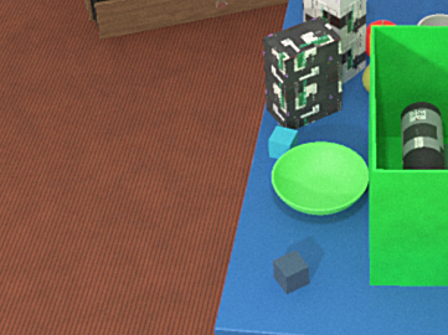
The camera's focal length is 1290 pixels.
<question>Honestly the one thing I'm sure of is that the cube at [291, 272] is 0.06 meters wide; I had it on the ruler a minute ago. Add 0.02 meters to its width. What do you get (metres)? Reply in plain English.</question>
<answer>That comes to 0.08 meters.</answer>
